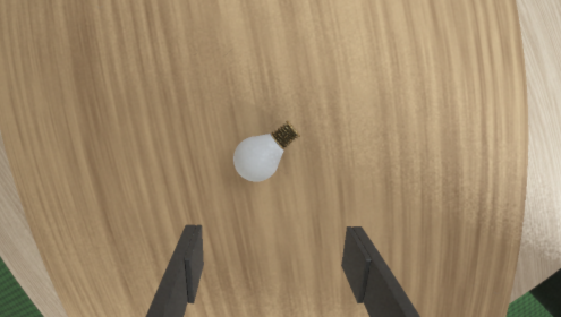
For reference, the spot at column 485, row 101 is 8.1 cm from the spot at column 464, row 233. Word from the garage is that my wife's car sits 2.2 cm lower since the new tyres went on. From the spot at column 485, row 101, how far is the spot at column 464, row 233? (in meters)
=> 0.081 metres
